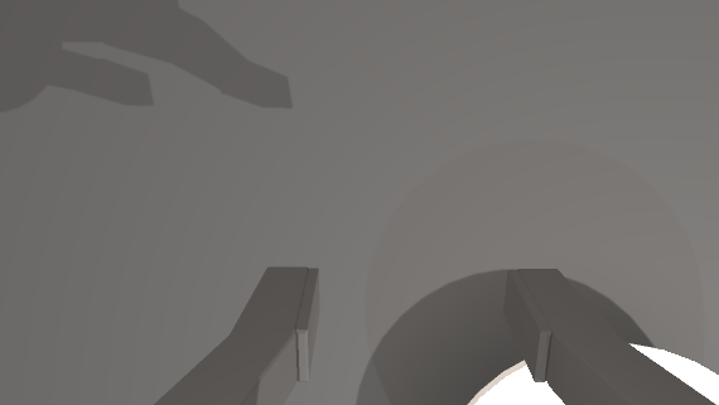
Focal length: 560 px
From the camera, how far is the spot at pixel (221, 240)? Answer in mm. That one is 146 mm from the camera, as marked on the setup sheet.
Using the given value, 146 mm.

